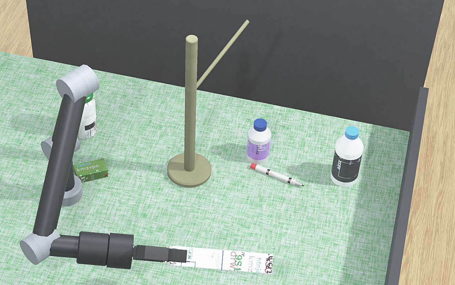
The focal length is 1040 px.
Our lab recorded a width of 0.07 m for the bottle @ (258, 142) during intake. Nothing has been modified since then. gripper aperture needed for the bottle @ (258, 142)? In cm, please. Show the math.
True span = 7.0 cm (from the question)
So the width is 7.0 cm.
